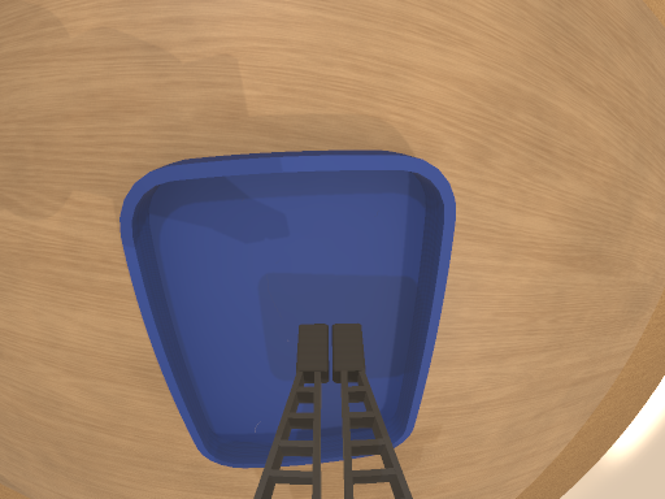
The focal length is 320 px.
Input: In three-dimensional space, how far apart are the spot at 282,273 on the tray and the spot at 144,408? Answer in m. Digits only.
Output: 0.117
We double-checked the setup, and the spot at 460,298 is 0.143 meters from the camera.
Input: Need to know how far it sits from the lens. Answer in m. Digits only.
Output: 0.143
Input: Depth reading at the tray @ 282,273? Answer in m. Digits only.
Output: 0.12
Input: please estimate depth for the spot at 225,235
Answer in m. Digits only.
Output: 0.111
